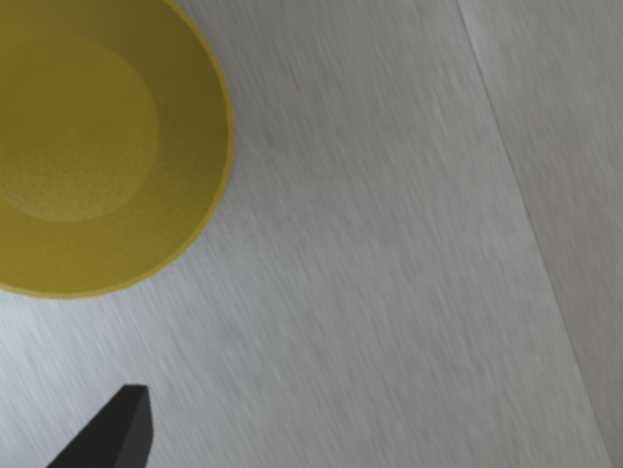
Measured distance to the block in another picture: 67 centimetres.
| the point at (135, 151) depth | 43.5 centimetres |
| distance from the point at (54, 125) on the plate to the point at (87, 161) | 2.3 centimetres |
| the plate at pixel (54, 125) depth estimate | 42.4 centimetres |
